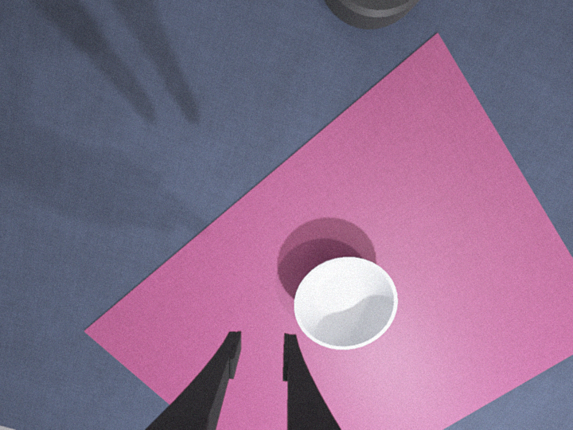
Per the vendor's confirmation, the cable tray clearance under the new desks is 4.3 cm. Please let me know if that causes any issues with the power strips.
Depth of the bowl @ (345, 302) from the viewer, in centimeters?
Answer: 25.2
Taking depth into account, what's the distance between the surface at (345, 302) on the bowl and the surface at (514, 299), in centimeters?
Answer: 17.5
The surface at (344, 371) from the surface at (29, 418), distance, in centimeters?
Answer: 37.2
